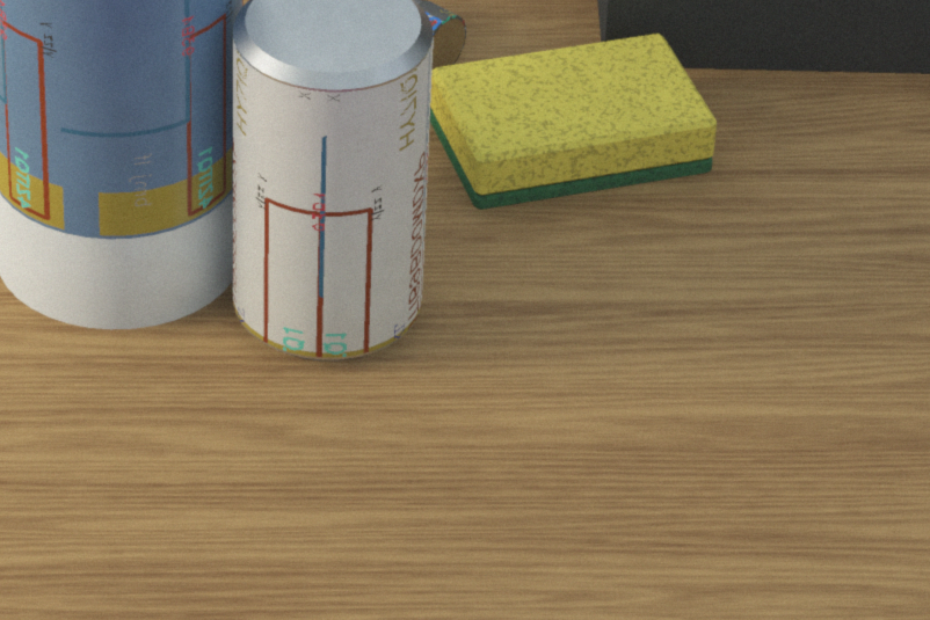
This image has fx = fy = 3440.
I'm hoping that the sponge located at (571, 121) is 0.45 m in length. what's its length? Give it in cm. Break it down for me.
Distance ≈ 127.1 cm
Edges: (440, 141), (703, 101)
Span in the image = √((703 − 440)² + (141 − 101)²) = 266 px
True span = distance × span in the image ÷ focal length = 127.1 × 266 ÷ 3440 = 9.8 cm
